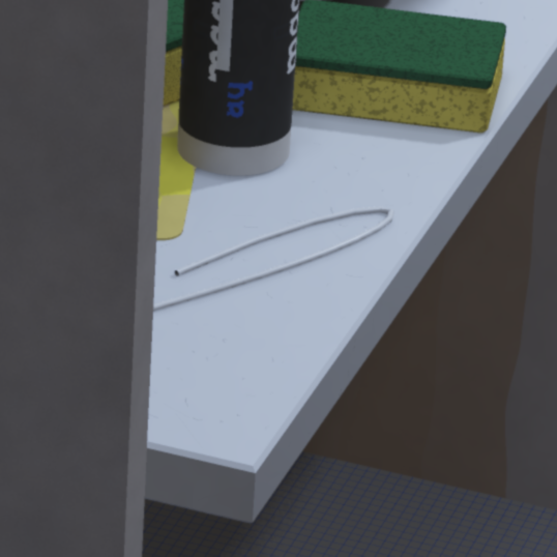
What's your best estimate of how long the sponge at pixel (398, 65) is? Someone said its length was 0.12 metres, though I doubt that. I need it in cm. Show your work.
Distance ≈ 208.9 cm
Opposite edges: (296, 54), (500, 78)
Apparent size = sqrt((500 - 296)^2 + (78 - 54)^2) = 205 px
Focal length ≈ 4270 px
Physical size = distance * apparent size / focal length = 208.9 * 205 / 4270 = 10.0 cm
